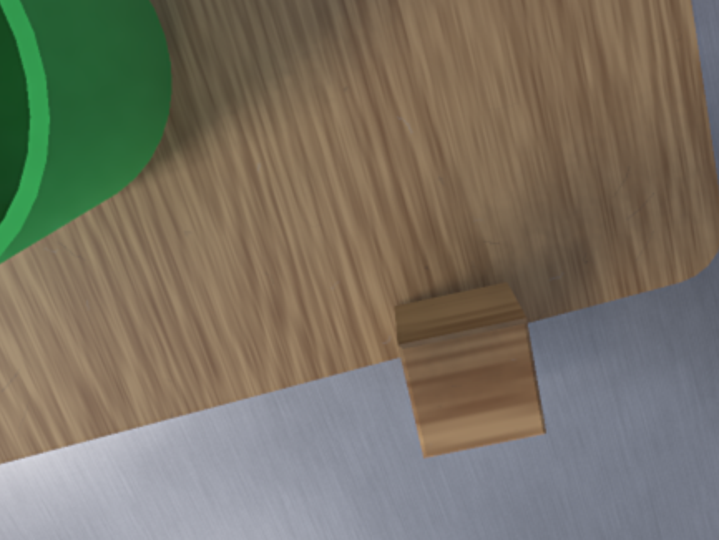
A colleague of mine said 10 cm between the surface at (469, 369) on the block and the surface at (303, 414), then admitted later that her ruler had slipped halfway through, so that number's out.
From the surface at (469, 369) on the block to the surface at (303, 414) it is 6 cm.
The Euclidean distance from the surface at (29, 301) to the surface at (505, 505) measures 15 cm.
